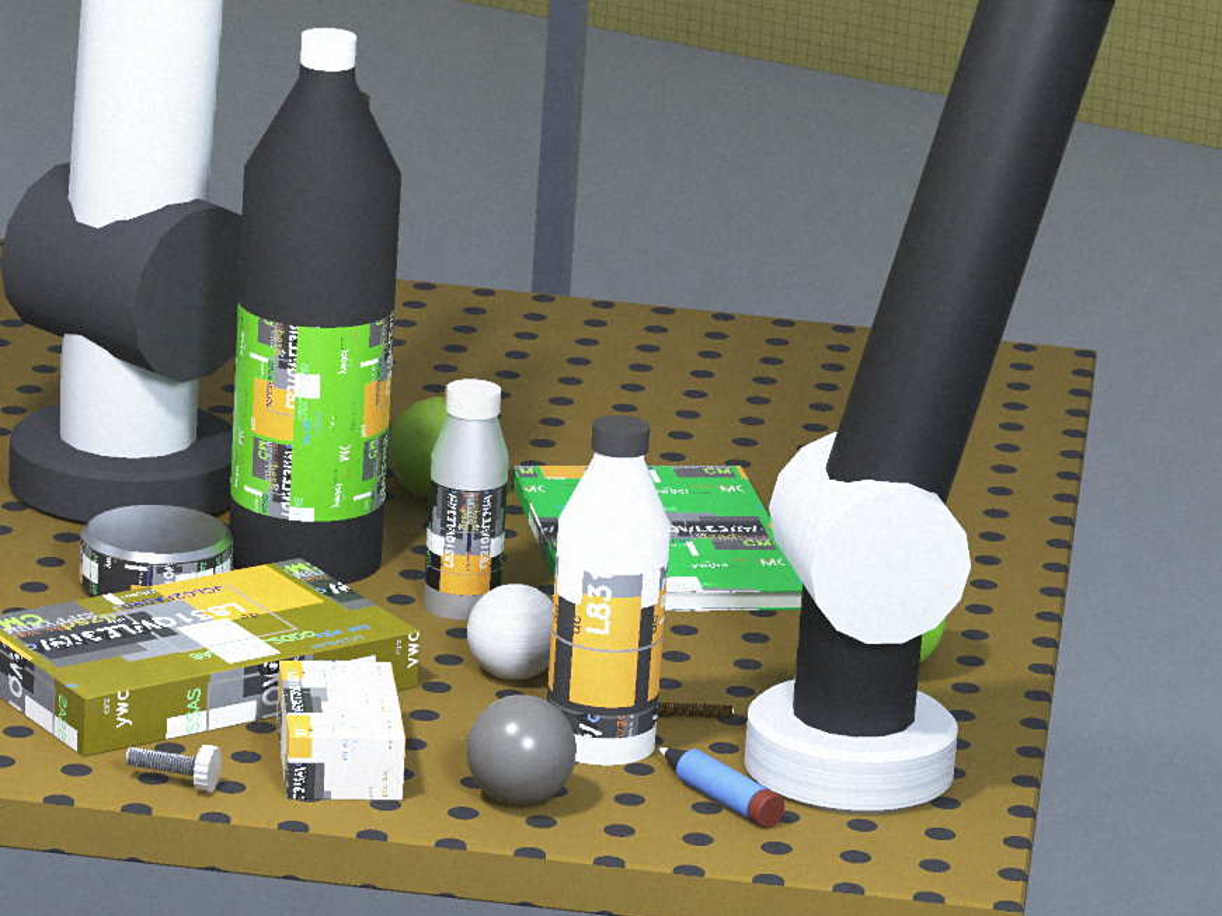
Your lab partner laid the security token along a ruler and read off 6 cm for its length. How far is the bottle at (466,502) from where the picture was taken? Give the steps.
Actual size ~ 13.6 cm
Edge pixels: (461, 619), (474, 380)
Size in pixels = sqrt((474 - 461)**2 + (619 - 380)**2) = 239 px
Focal length ~ 5100 px
Distance from the camera = focal length * actual size / size in pixels = 5100 * 13.6 / 239 = 290.2 cm
